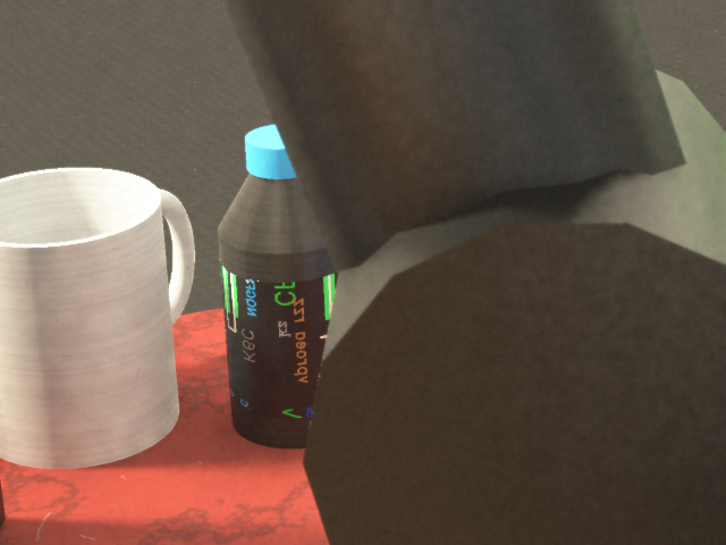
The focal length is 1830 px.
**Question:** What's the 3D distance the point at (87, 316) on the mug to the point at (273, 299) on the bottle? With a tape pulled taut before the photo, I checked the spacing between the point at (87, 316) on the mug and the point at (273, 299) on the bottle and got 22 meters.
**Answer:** It looks closer to 0.076 meters, so I'd double-check that 22 meters.

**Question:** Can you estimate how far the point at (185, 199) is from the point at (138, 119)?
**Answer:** 0.416 meters.

